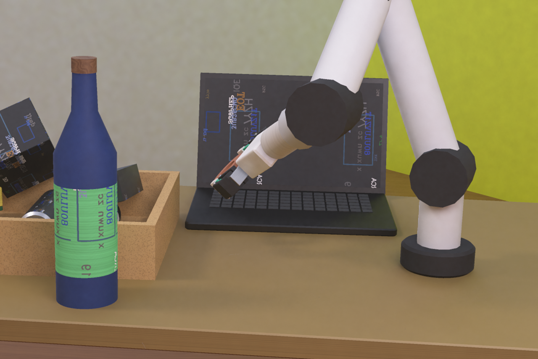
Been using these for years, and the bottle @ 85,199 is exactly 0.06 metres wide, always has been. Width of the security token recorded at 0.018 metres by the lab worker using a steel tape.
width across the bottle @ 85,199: 0.06 metres.
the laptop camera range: 1.45 metres.
